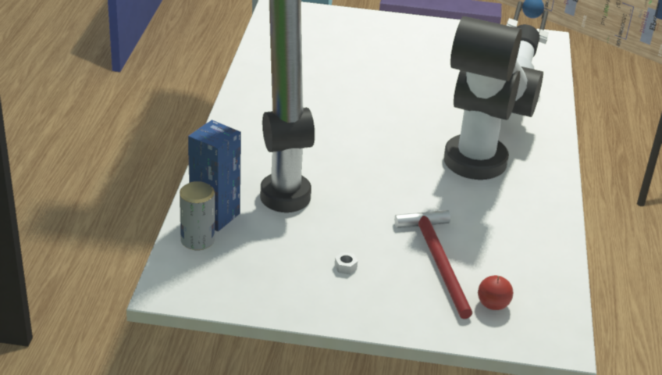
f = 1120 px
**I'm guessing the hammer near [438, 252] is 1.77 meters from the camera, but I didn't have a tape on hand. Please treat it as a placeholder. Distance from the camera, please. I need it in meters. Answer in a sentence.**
That's 2.15 meters.

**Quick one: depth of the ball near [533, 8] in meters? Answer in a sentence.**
I'd estimate 2.7 meters.

